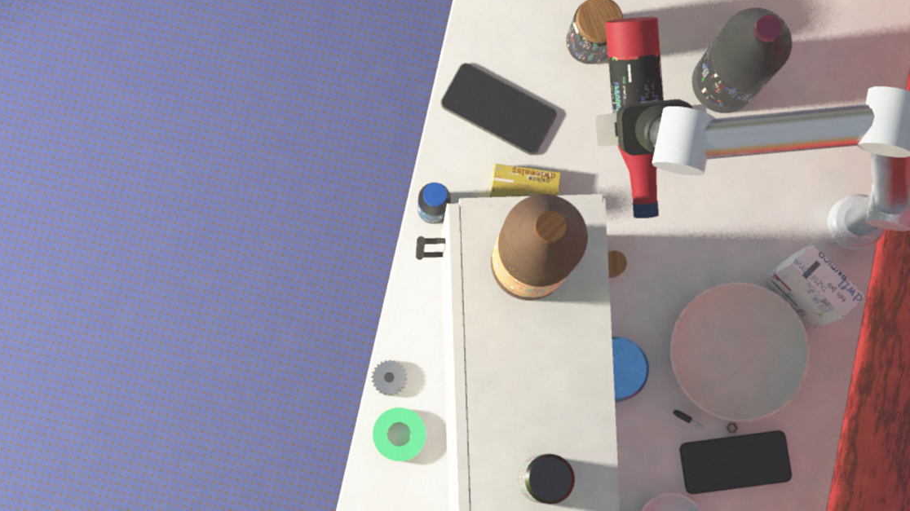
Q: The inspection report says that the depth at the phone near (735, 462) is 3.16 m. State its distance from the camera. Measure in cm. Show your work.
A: Distance = 316.0 cm (your figure)
No estimate is needed, so the answer is 316.0 cm.
